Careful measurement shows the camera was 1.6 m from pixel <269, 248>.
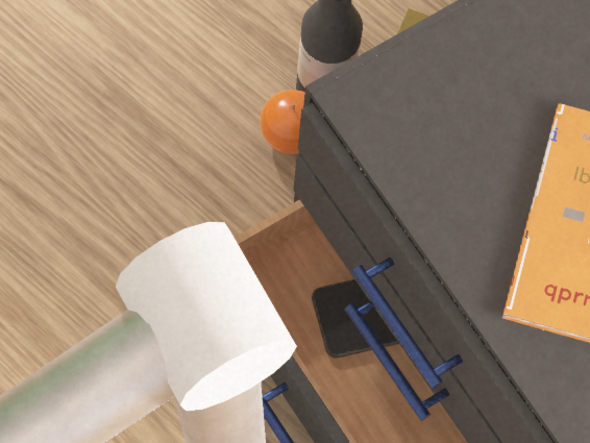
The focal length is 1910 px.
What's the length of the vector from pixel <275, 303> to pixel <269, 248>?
about 0.05 m
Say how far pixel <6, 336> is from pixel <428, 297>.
about 0.4 m
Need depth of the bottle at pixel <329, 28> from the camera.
about 1.54 m
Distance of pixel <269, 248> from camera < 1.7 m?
yes
